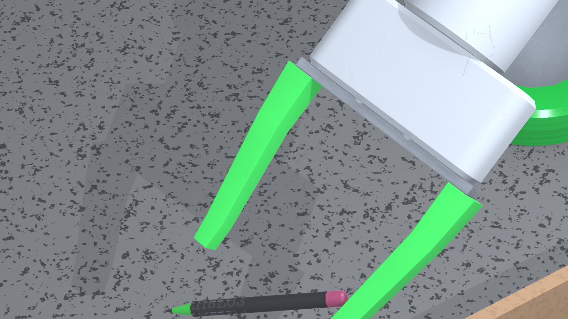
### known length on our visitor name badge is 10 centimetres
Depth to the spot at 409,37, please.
It's 74.4 centimetres away.

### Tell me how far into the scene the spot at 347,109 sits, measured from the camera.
106.6 centimetres from the camera.

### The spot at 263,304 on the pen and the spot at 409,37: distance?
Around 16.4 centimetres, point to point.

